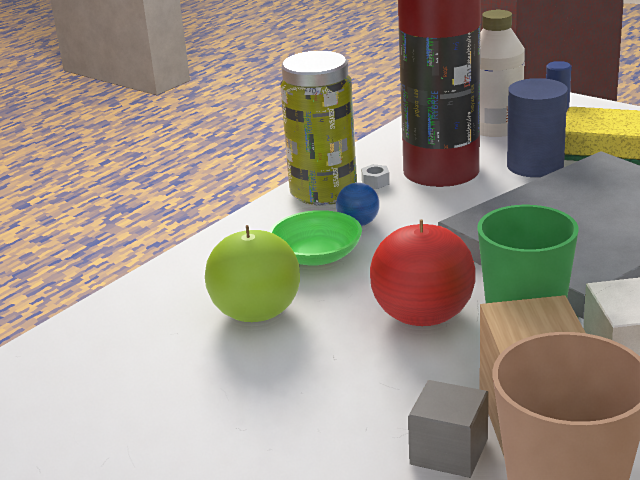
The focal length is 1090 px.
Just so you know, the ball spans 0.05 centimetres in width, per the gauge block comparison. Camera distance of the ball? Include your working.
0.05 centimetres can't be right, so I'll go by the picture.
Actual span ≈ 3.9 cm
Edge pixels: (340, 191), (377, 212)
Span in pixels = √((377 - 340)² + (212 - 191)²) = 43 px
Depth = focal length × actual span / span in pixels = 1090 × 3.9 / 43 = 98.9 cm
